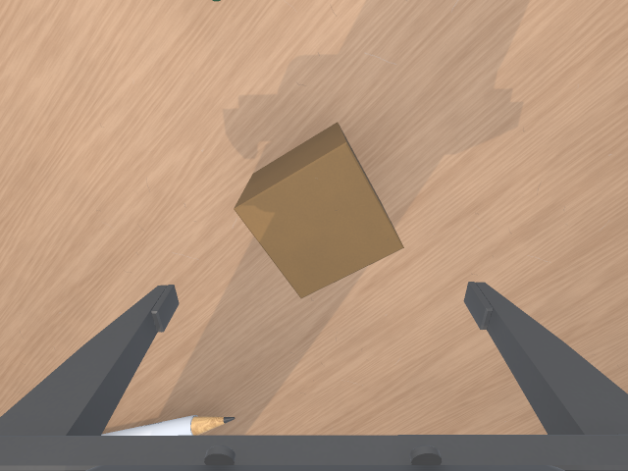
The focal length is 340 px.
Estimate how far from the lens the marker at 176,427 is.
approximately 27.2 cm
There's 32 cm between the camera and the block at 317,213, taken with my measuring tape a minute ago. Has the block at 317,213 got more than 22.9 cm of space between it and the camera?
yes
